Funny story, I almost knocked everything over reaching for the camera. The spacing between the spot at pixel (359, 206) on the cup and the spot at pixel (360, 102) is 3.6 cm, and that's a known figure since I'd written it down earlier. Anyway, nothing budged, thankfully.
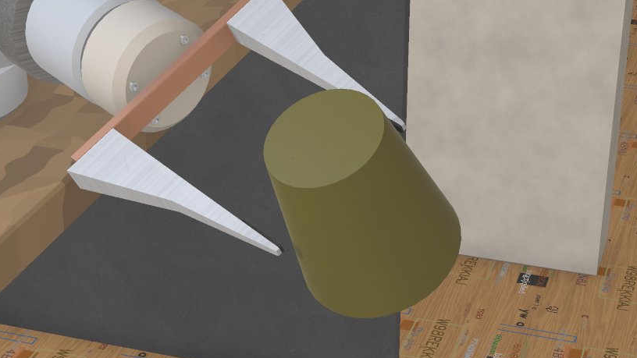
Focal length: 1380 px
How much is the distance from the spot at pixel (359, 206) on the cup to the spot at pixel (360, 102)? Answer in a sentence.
It comes to 3.6 cm.
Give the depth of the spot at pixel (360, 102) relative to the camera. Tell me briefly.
46.1 cm.
